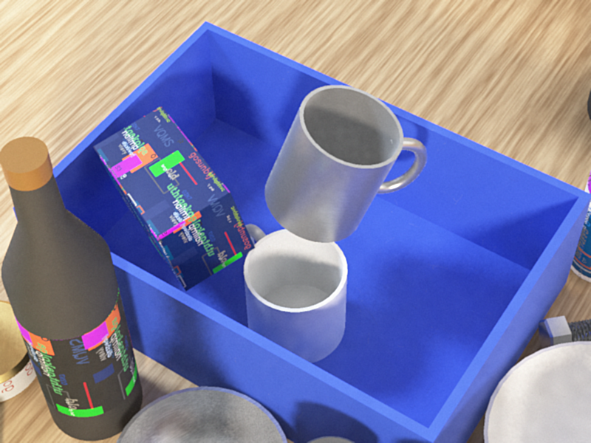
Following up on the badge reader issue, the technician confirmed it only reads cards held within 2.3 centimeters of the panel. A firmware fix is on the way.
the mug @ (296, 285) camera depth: 100.1 centimeters
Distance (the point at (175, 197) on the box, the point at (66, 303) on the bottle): 15 centimeters
